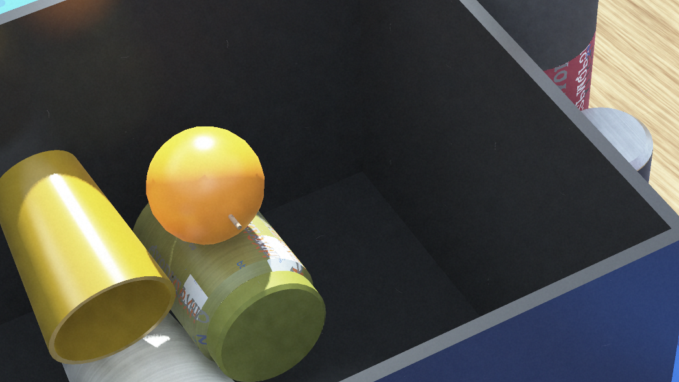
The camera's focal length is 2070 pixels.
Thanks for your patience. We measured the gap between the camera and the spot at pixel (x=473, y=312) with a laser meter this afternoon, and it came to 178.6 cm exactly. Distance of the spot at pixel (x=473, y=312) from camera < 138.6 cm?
No.
